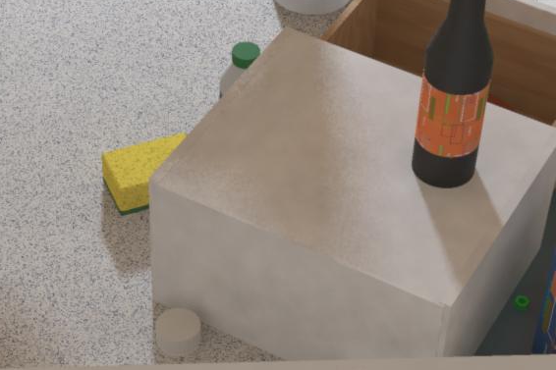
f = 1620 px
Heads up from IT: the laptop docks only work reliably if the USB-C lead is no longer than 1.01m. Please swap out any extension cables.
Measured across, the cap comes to 0.04m.
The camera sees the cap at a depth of 1.57m.
